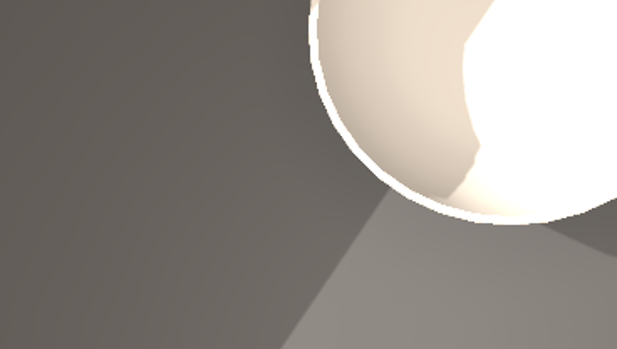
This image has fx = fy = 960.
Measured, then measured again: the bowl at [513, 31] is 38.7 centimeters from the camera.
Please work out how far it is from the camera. 38.7 centimeters.
